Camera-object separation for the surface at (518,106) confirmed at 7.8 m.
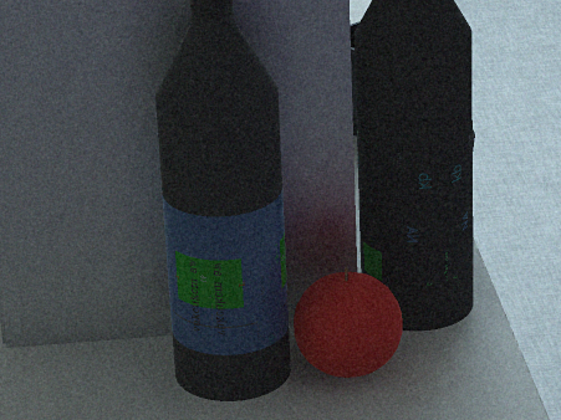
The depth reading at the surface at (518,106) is 7.8 m.
